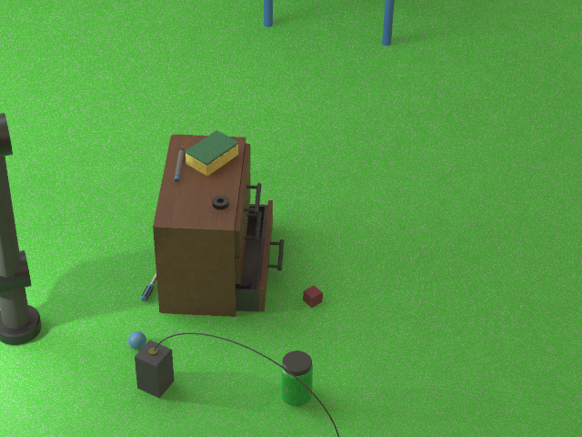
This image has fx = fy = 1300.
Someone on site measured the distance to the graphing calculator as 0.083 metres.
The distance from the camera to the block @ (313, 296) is 3.1 metres.
